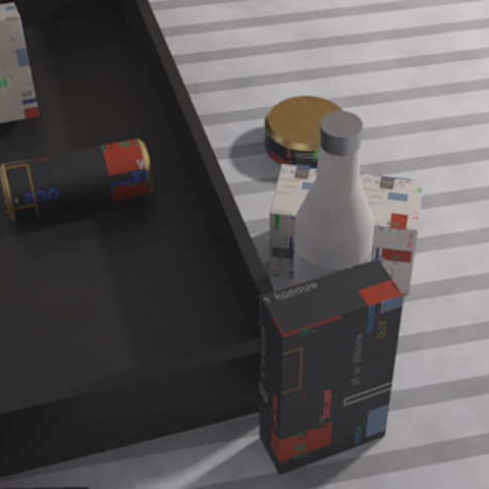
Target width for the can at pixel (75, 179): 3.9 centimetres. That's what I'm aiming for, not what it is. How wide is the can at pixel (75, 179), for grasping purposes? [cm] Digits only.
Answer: 5.2
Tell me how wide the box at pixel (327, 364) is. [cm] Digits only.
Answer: 9.8
